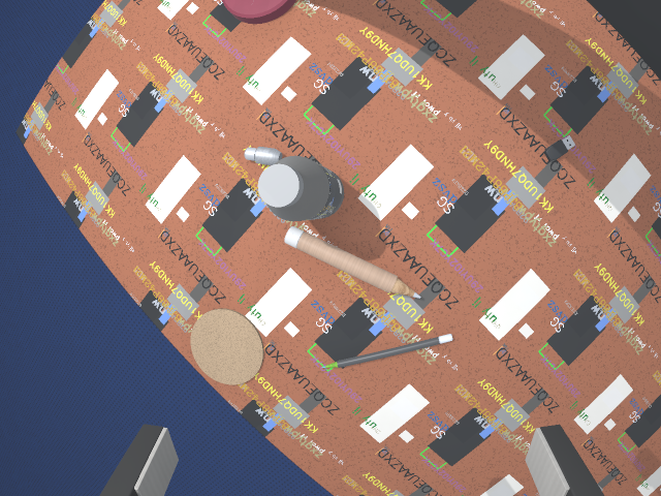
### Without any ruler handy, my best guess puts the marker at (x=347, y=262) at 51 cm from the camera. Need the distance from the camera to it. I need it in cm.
40.9

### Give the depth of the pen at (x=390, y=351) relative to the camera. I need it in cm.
42.1

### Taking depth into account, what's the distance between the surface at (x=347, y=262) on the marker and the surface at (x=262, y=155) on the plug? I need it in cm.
13.8

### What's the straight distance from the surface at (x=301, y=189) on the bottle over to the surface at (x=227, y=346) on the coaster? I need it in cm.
24.3

